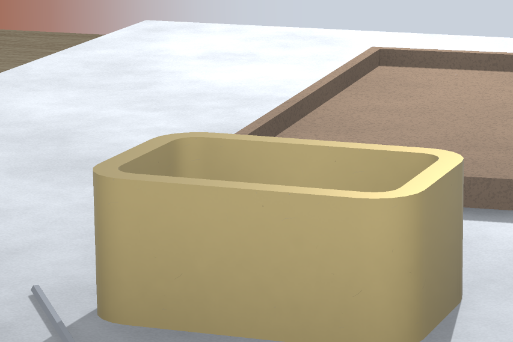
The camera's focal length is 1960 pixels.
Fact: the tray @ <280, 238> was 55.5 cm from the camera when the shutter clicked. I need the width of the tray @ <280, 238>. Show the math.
Distance from the camera: about 55.5 cm (as stated)
Endpoints: (94, 227), (462, 253)
Size in pixels = sqrt((462 - 94)^2 + (253 - 227)^2) = 369 px
Actual size = distance from the camera * size in pixels / focal length = 55.5 * 369 / 1960 = 10.4 cm
